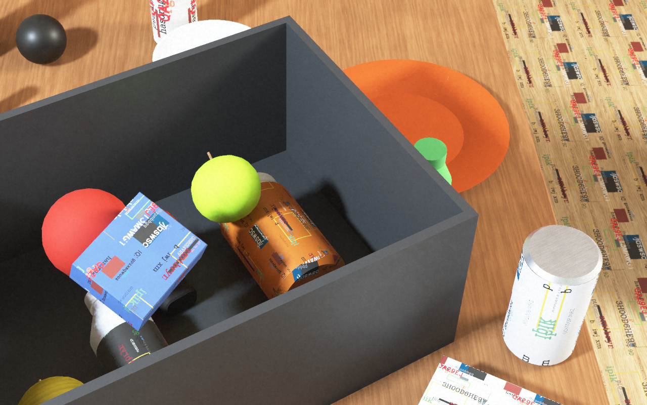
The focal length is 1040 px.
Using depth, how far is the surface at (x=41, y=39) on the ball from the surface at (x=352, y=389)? 54.9 cm
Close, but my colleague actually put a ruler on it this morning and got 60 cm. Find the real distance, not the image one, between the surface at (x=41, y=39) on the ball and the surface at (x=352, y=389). 60 cm
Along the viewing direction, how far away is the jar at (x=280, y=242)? 101.2 cm
